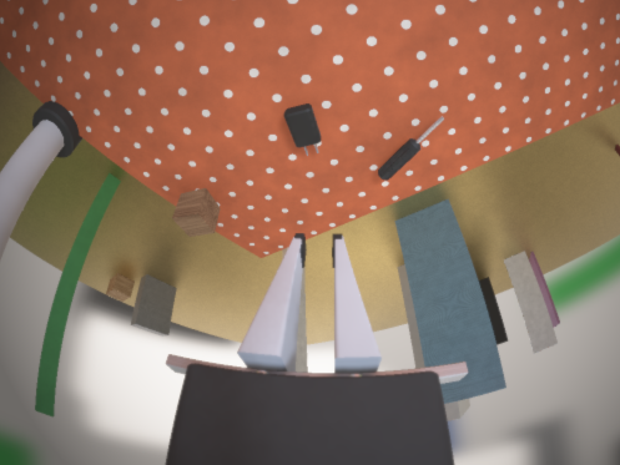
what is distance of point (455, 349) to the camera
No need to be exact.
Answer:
Close to 124 cm.
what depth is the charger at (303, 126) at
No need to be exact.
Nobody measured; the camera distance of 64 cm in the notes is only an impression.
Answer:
Looks like 28 cm.
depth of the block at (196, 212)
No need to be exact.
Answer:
The block at (196, 212) sits about 36 cm away.
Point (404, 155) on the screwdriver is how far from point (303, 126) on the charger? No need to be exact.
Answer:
Somewhere around 13 cm.
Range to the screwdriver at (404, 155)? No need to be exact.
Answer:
I'd estimate 31 cm.
